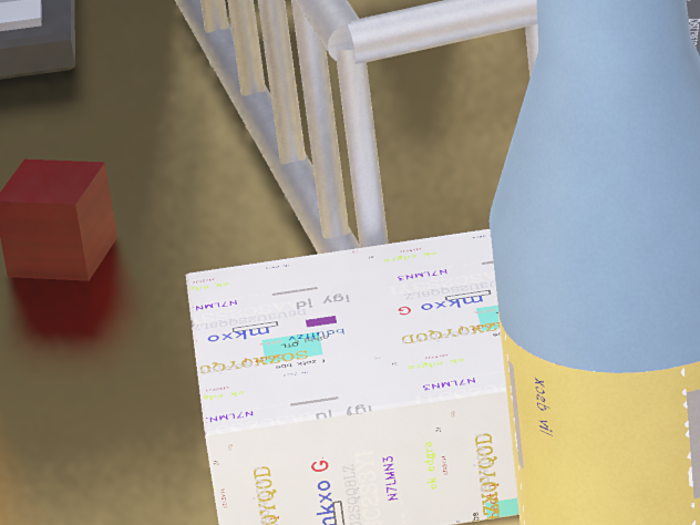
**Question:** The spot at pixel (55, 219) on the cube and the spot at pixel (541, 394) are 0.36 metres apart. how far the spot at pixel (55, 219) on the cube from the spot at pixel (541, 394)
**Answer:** I get 0.36 metres.

